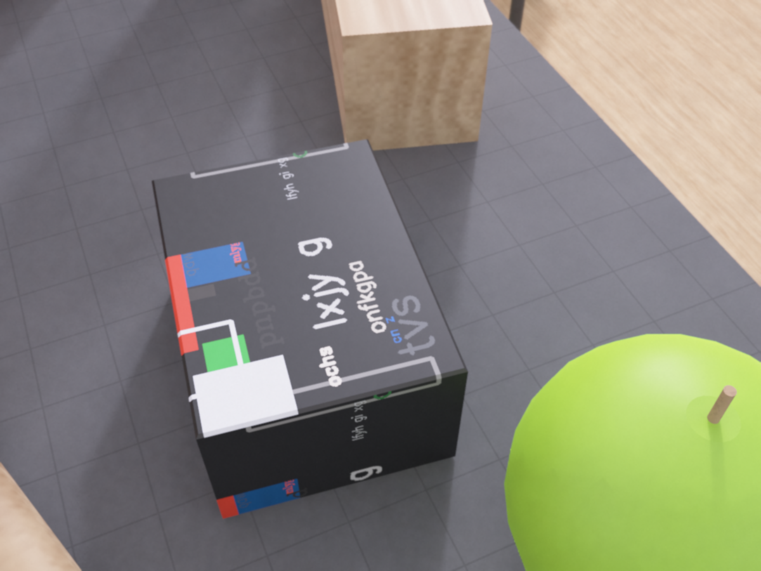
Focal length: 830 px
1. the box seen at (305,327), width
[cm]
6.5
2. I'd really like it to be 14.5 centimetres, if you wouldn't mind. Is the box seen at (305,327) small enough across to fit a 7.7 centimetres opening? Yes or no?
Yes.
